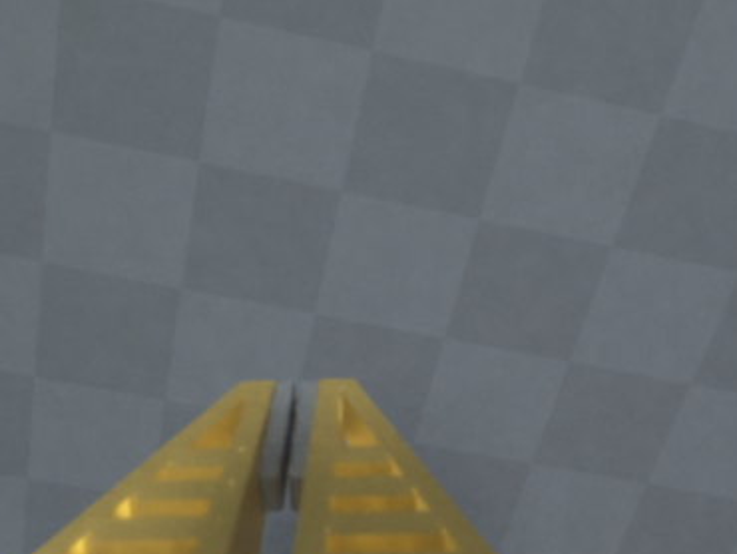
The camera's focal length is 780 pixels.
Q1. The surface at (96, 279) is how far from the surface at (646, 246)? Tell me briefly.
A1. Measured in 3D, the distance from the surface at (646, 246) to the surface at (96, 279) is 12.1 centimeters.

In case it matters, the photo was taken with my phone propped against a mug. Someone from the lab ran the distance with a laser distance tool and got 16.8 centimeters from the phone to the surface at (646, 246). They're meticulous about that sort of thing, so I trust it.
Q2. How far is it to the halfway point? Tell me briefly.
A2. It works out to 8.4 centimeters.

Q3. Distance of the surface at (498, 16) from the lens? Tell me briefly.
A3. Measured from the camera, the surface at (498, 16) is 14.6 centimeters away.

